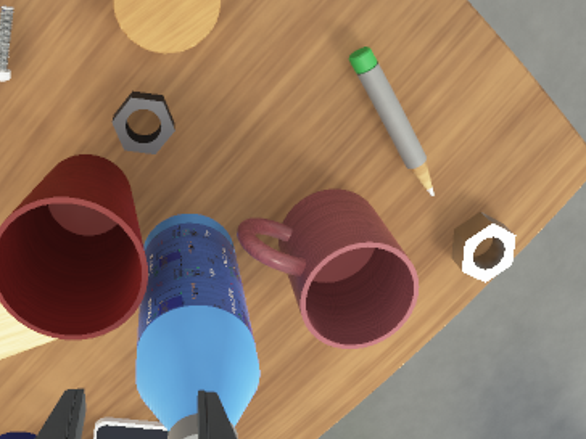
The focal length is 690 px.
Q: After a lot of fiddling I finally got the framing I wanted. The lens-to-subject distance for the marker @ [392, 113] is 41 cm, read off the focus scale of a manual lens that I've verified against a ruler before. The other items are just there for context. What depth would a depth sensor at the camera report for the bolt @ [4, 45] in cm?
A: 35.8 cm.
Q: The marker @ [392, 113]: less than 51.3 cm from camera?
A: Yes.
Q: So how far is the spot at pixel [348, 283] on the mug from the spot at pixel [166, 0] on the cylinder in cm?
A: 21.8 cm.
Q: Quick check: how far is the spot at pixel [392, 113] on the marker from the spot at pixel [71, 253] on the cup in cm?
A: 21.1 cm.
